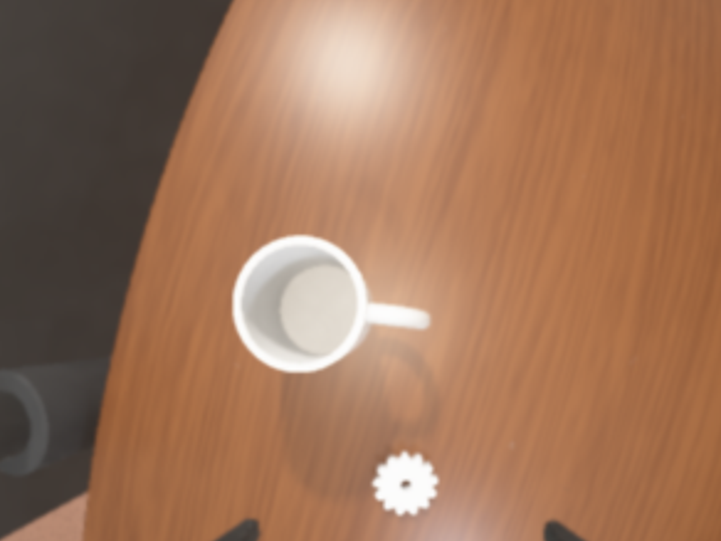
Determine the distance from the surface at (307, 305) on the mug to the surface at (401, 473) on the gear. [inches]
Around 5.3 inches.

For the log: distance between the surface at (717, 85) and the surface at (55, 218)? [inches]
Around 33.9 inches.

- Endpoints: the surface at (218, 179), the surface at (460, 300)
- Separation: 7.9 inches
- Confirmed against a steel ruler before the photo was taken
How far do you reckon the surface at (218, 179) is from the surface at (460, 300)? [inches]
7.9 inches.

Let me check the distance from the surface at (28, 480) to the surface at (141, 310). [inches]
Around 25.8 inches.

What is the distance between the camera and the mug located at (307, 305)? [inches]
Around 14.8 inches.

